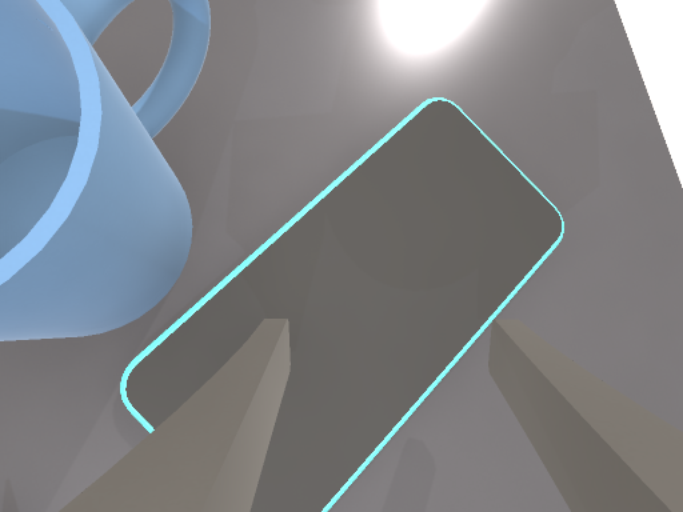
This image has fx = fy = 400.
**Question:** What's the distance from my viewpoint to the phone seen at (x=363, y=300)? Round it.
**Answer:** about 0.14 m

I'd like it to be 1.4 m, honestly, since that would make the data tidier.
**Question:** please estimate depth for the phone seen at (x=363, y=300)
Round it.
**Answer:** about 0.14 m

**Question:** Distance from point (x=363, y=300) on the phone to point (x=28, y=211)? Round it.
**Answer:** about 0.11 m

